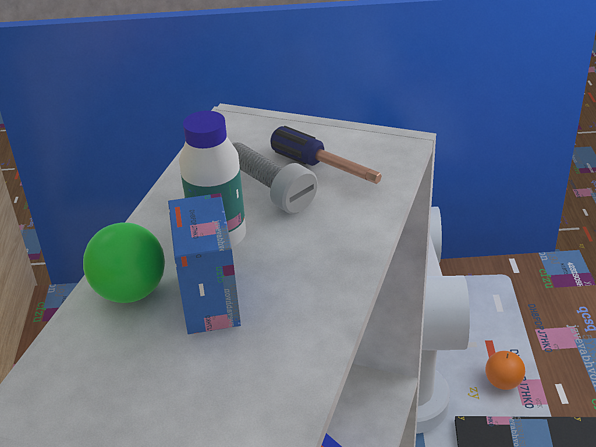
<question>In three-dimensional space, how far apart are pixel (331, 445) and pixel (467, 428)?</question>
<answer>528 millimetres.</answer>
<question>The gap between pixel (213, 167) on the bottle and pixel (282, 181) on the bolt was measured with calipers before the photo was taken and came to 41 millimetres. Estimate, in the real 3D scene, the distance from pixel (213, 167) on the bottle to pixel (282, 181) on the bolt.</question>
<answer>41 millimetres.</answer>
